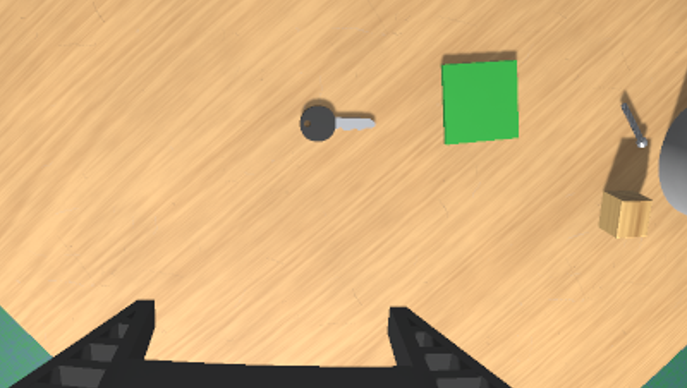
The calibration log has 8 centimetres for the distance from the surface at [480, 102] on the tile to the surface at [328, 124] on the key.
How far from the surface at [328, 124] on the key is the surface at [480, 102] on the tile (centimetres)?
8

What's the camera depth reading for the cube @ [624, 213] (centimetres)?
34

